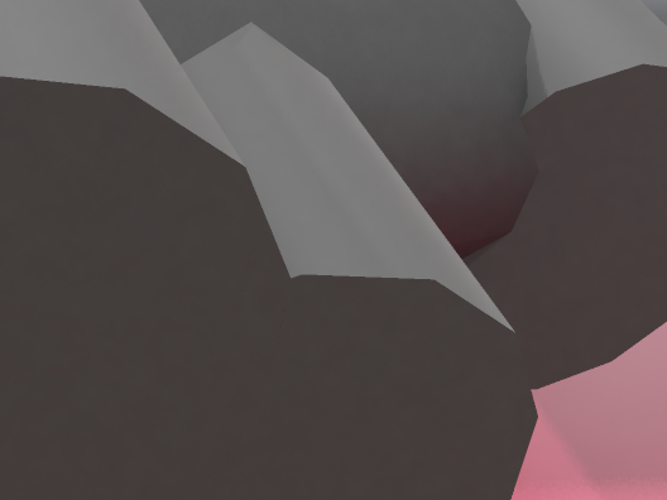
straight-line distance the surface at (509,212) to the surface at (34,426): 19.2 centimetres
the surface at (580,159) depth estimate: 41.6 centimetres
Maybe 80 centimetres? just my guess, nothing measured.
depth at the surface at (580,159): 41.6 centimetres
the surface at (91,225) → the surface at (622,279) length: 25.2 centimetres
